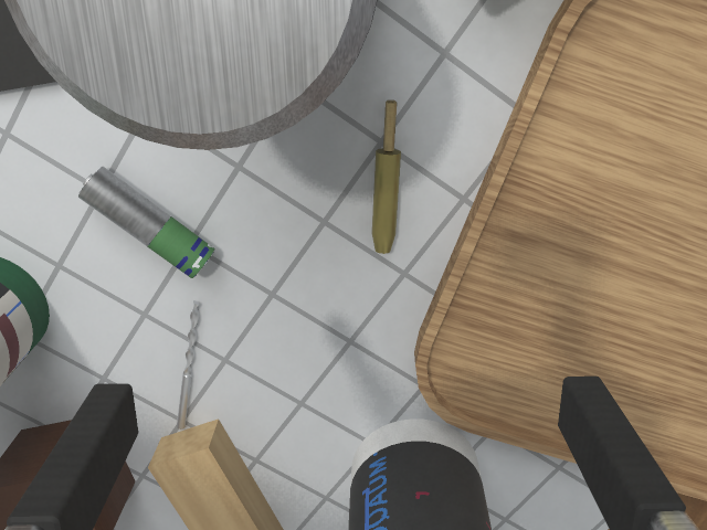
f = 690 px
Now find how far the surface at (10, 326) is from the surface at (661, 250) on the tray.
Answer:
approx. 24.3 cm
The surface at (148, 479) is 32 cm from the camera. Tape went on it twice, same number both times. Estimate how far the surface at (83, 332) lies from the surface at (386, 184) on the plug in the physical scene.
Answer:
approx. 14.2 cm
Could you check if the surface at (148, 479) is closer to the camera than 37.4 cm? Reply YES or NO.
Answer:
YES
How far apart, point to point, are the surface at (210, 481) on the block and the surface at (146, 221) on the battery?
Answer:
approx. 11.6 cm
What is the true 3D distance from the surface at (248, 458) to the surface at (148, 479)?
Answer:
approx. 4.8 cm
